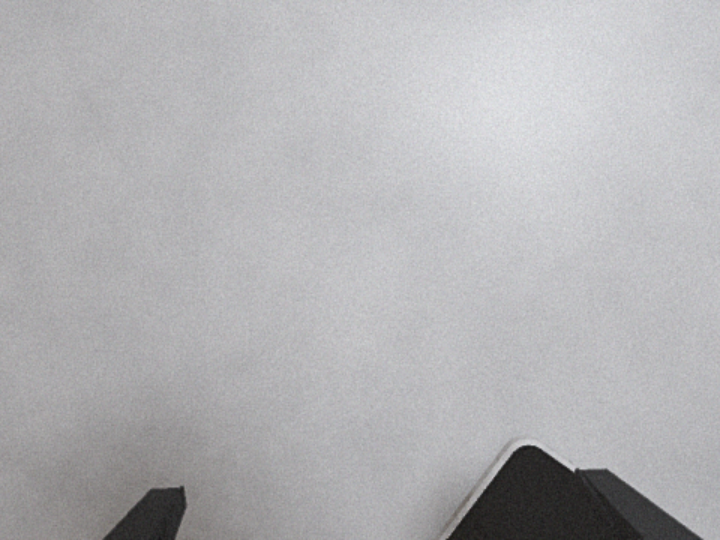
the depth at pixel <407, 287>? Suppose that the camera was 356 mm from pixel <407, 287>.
356 mm
